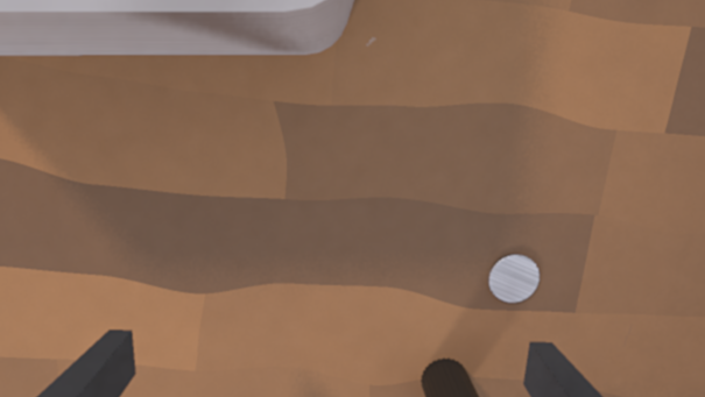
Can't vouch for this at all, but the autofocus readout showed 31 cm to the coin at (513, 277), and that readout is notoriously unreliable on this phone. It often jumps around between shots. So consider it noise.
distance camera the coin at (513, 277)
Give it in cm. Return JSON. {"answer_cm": 16.9}
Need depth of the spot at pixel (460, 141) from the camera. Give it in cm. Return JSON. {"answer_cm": 16}
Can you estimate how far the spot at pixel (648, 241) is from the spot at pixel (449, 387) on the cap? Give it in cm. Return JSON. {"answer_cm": 8.8}
